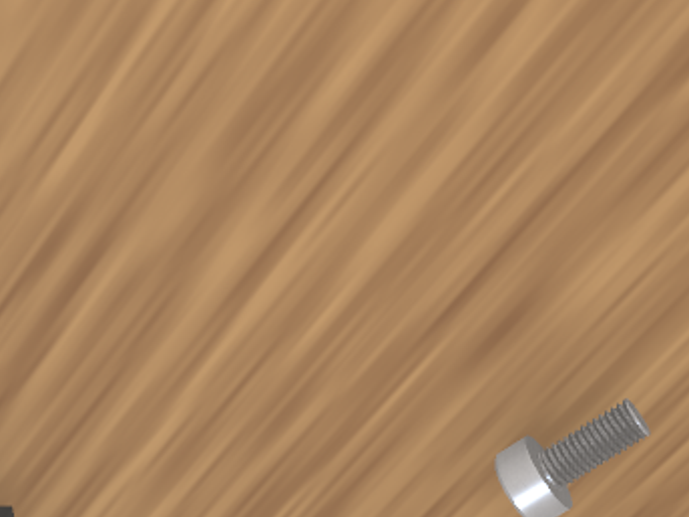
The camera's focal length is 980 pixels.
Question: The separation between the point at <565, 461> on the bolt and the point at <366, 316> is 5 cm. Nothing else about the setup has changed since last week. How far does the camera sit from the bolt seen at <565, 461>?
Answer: about 20 cm

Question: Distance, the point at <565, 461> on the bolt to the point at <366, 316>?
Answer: 5 cm

